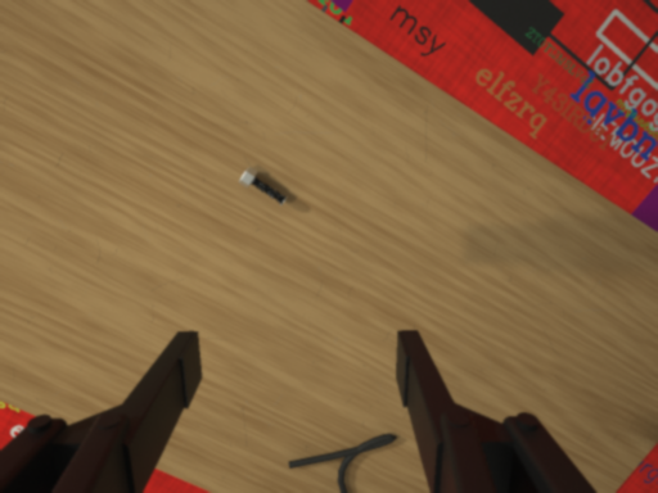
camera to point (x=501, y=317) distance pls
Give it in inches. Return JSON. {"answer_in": 11.4}
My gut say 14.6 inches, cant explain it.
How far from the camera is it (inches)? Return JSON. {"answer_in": 11.4}
